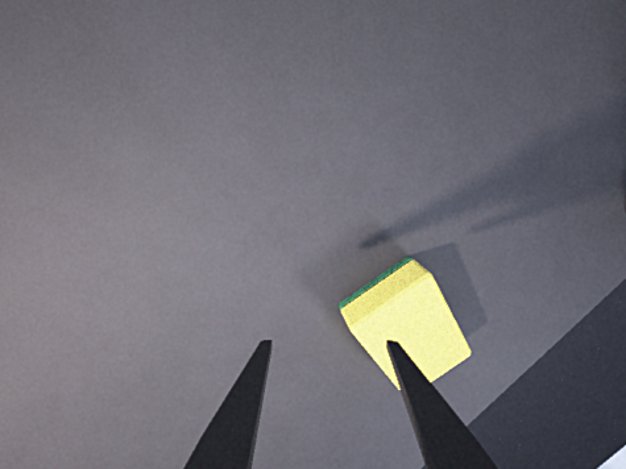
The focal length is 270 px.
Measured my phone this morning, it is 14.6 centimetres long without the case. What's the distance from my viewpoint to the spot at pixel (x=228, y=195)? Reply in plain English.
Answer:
That's 16.4 centimetres.
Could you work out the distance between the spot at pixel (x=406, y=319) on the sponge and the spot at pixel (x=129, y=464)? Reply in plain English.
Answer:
About 26.2 centimetres.
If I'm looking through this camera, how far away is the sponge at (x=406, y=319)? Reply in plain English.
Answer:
I'd say 20 centimetres.
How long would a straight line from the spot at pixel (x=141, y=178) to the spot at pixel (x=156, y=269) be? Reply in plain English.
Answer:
5.8 centimetres or so.
